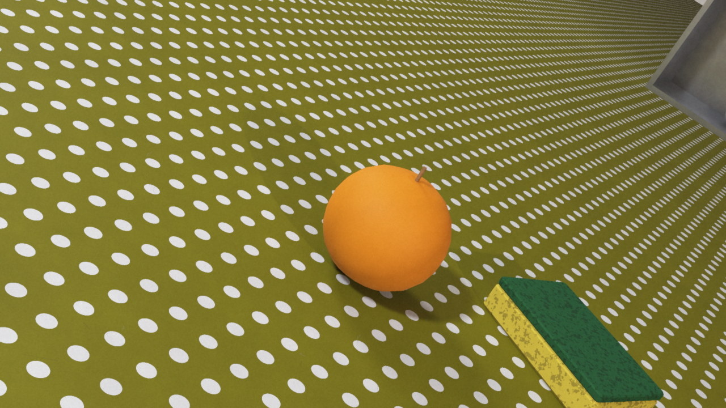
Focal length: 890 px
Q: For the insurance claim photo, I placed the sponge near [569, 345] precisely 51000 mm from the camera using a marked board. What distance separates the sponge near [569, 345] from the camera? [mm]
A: I think there's been a mix-up: it looks like 565 mm, not 51000 mm.
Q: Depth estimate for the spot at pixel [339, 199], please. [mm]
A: 528 mm
